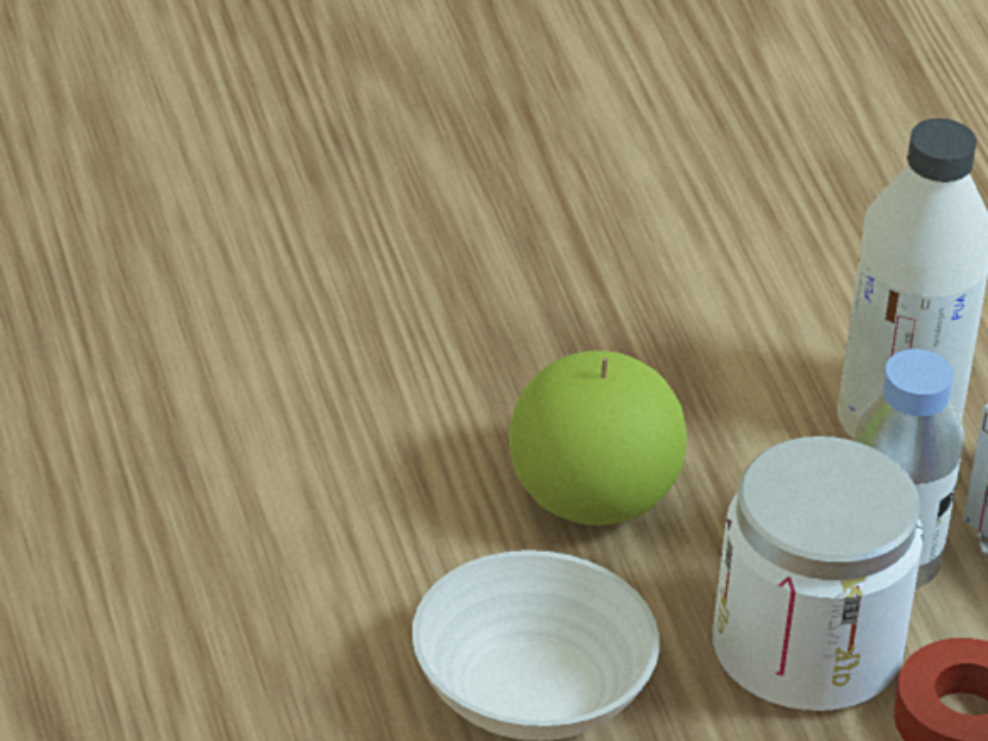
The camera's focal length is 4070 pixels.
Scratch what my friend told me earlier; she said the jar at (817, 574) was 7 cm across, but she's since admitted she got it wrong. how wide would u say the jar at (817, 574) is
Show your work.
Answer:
Depth: about 175.4 cm
Edges: (723, 557), (912, 589)
Span in pixels = sqrt((912 - 723)^2 + (589 - 557)^2) = 192 px
Real span = depth * span in pixels / focal length = 175.4 * 192 / 4070 = 8.3 cm
